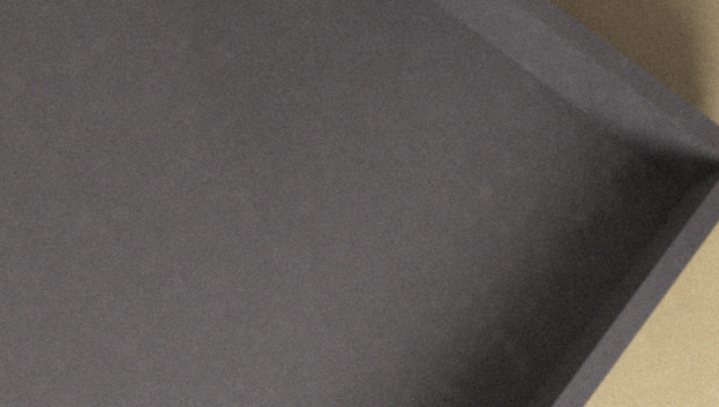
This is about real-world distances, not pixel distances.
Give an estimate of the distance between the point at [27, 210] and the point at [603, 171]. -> 0.111 m.
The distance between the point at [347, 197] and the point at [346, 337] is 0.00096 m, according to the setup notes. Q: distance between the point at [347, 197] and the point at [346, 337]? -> It looks closer to 0.027 m, so I'd double-check that 0.00096 m.
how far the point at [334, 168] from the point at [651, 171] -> 0.062 m.
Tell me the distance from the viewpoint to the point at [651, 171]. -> 0.172 m.
